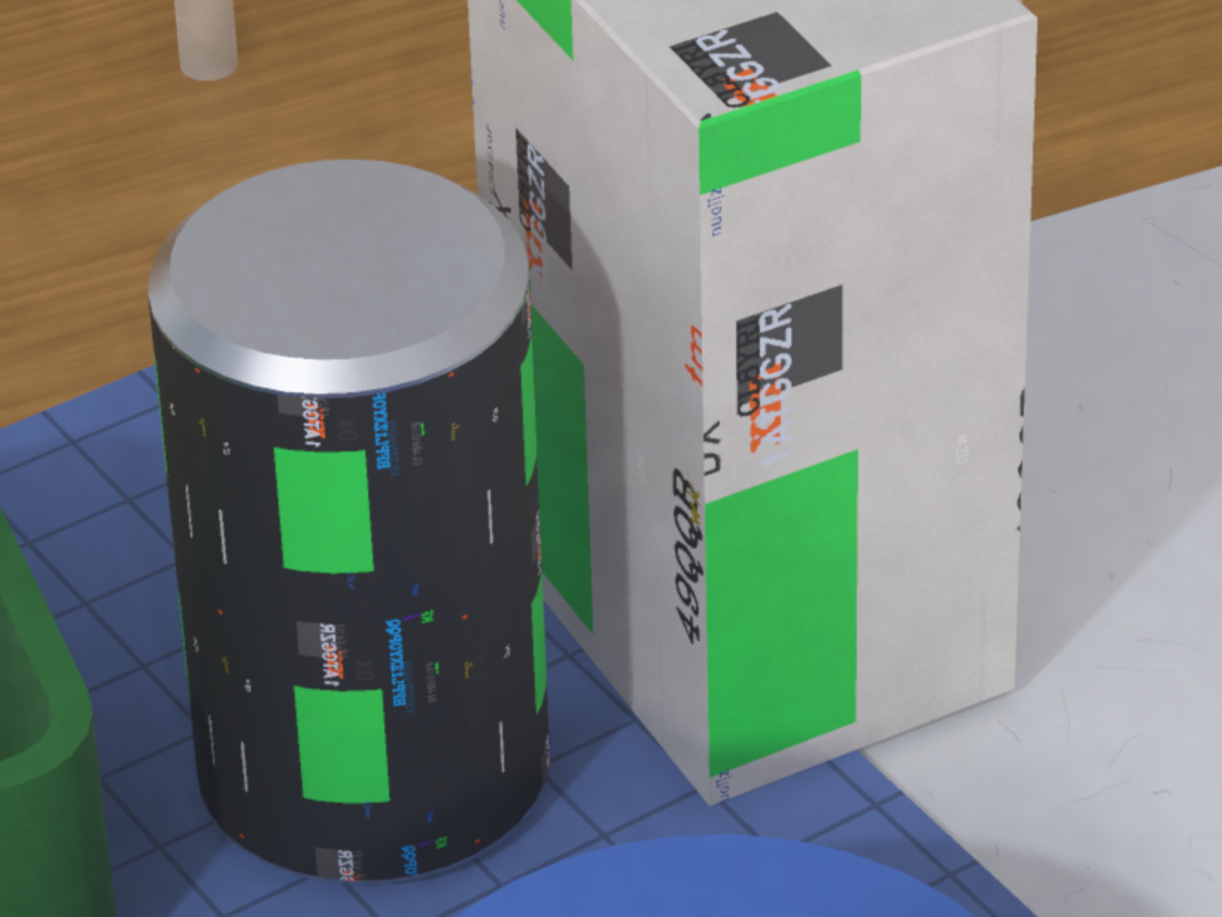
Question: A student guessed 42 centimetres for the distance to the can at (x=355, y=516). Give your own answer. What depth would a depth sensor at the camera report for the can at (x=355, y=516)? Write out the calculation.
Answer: Physical size ≈ 13.3 cm
Endpoints: (331, 159), (371, 883)
Apparent size = √((371 − 331)² + (883 − 159)²) = 725 px
Focal length ≈ 4940 px
Depth = focal length × physical size ÷ apparent size = 4940 × 13.3 ÷ 725 = 90.6 cm
